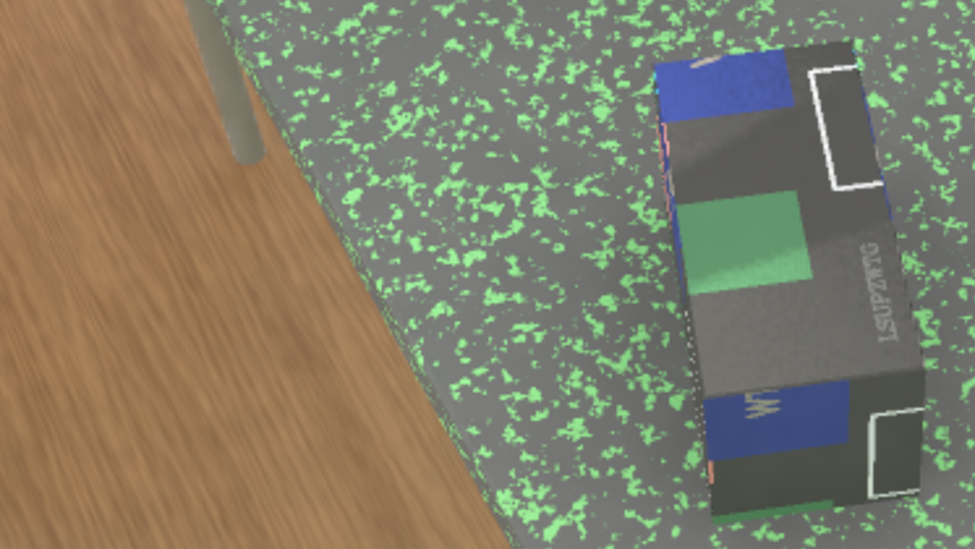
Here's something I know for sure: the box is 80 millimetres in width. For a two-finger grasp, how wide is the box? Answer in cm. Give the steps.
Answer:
True span = 8.0 cm (from the question)
So the width is 8.0 cm.
